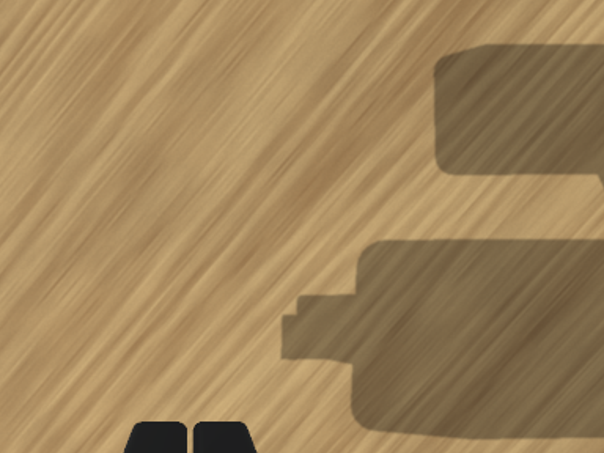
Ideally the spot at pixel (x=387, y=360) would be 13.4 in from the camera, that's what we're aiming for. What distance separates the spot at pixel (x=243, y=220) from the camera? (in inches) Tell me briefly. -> The spot at pixel (x=243, y=220) sits about 7.8 in away.
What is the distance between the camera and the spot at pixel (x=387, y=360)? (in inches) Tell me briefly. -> Somewhere near 8.5 in.
